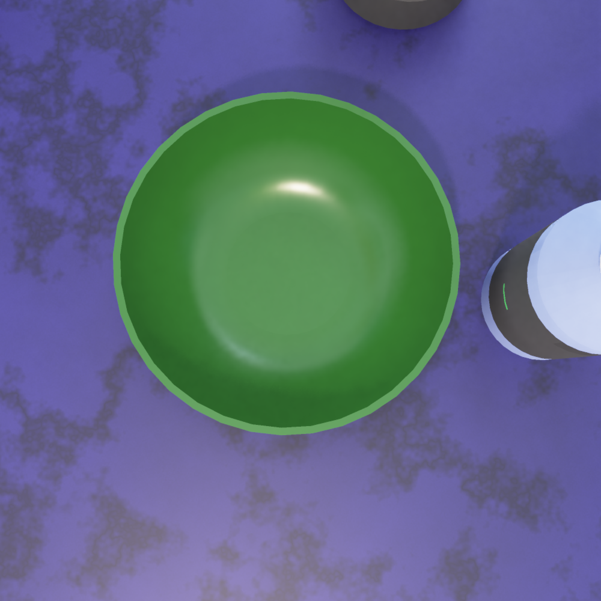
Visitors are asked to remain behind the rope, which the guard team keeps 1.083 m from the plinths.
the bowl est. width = 0.143 m
